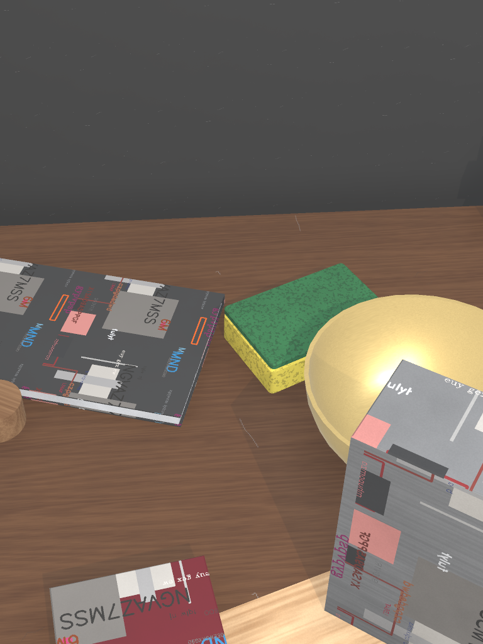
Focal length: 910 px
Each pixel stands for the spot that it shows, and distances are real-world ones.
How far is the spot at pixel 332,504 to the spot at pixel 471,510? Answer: 189 millimetres
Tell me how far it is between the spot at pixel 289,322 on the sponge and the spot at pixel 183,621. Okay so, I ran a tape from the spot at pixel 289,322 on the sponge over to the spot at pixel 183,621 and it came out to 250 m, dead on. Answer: It looks closer to 247 millimetres, so I'd double-check that 250 m.
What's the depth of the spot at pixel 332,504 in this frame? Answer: 596 millimetres
